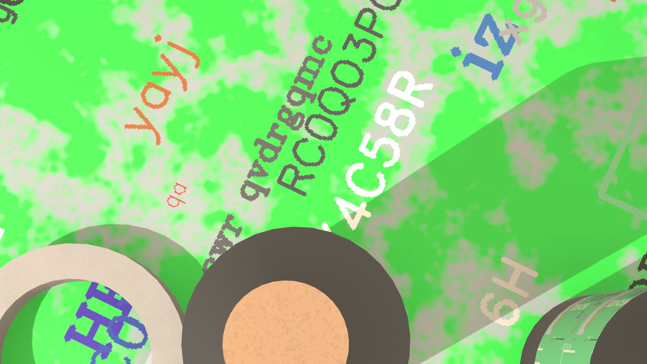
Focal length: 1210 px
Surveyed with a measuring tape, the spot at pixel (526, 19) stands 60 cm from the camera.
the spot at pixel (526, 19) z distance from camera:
60 cm
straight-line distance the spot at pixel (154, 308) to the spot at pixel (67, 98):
11.6 cm
